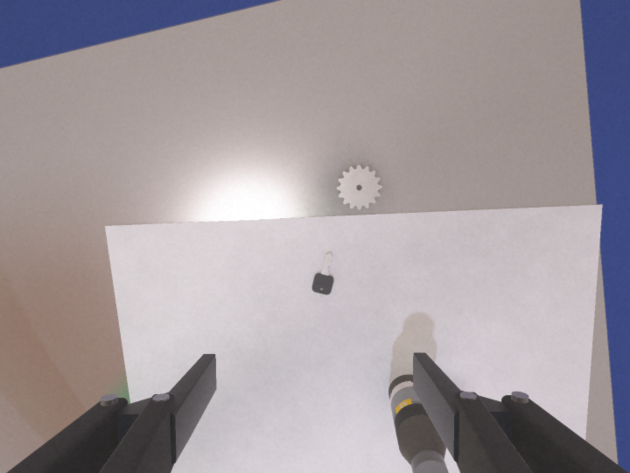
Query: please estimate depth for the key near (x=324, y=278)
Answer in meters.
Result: 0.457 meters.
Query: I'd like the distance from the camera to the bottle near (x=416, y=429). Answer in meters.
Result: 0.382 meters.
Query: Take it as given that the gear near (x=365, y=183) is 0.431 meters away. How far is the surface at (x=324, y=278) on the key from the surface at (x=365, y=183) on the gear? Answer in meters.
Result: 0.114 meters.
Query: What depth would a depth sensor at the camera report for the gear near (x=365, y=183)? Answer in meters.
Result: 0.431 meters.
